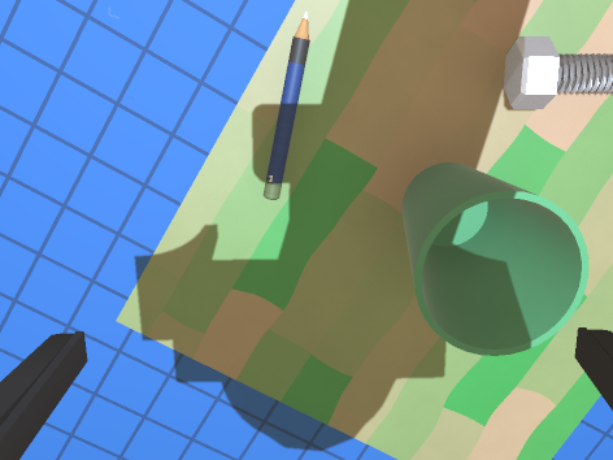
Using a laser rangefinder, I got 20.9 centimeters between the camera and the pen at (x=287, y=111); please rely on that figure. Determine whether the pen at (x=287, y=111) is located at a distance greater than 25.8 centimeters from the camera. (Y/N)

N

